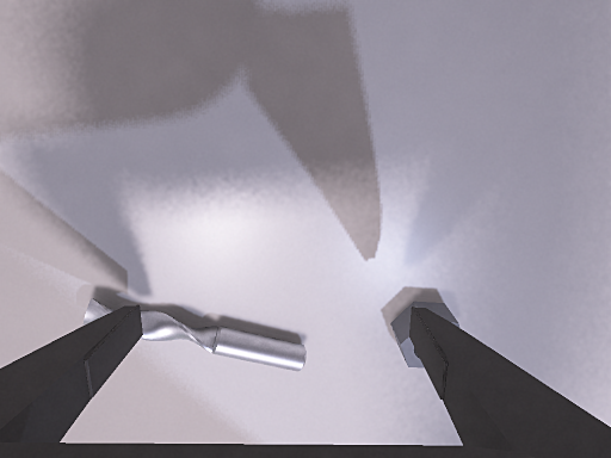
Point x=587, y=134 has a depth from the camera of 14.2 cm.
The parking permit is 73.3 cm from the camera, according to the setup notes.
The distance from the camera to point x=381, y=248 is 15.4 cm.
